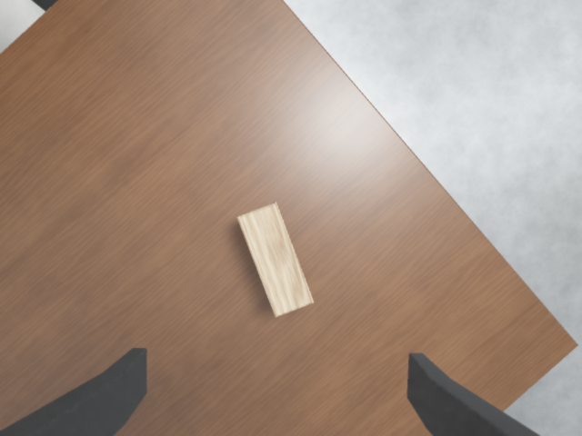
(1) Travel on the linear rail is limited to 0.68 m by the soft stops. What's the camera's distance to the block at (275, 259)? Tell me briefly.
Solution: 0.295 m, roughly.
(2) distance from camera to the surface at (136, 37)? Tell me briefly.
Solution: The depth is 0.328 m.
